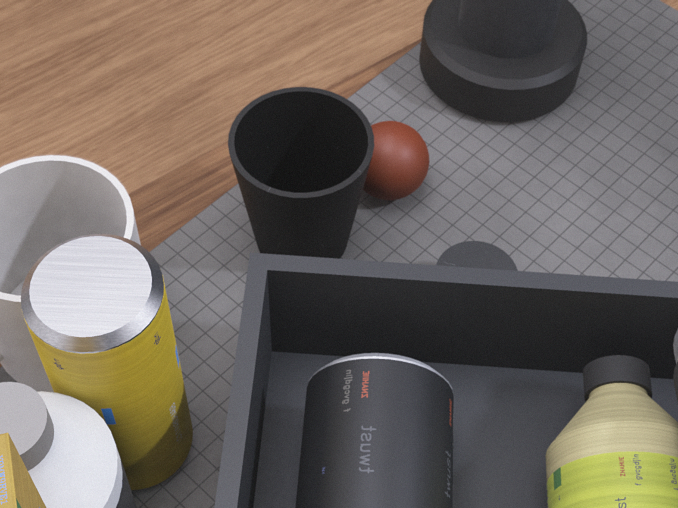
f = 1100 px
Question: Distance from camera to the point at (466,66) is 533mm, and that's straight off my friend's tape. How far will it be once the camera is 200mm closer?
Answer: Going by the figure you gave, it's 333mm.

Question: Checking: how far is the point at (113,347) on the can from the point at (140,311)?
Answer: In the real scene, the point at (113,347) on the can and the point at (140,311) are separated by 14mm, point to point.

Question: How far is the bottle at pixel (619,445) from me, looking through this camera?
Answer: Along the camera's viewing axis, the bottle at pixel (619,445) is 387mm out.

